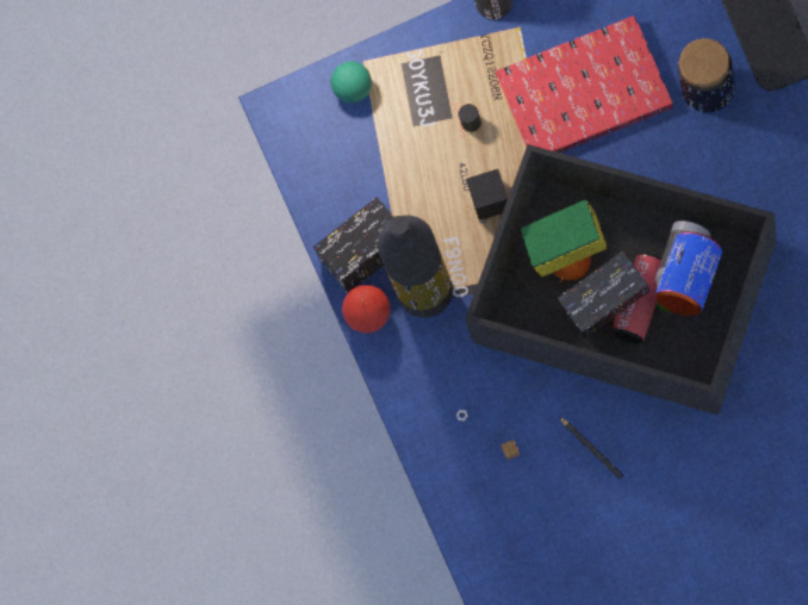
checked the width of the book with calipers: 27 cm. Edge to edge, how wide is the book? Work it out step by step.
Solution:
True size ≈ 27.0 cm (from the question)
No estimate is needed, so the answer is 27.0 cm.
